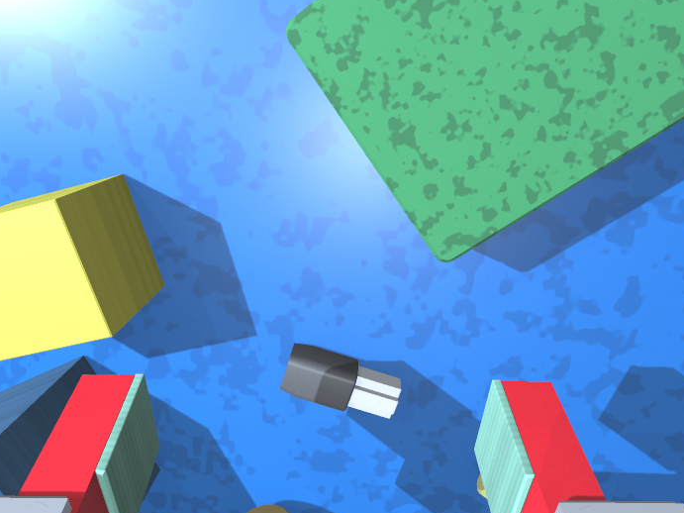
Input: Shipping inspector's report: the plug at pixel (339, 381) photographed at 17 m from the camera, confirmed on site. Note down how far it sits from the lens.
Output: About 17 centimeters, going by the photo. Is 17 m a typo?
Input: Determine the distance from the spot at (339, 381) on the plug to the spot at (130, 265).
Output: Roughly 7 centimeters.
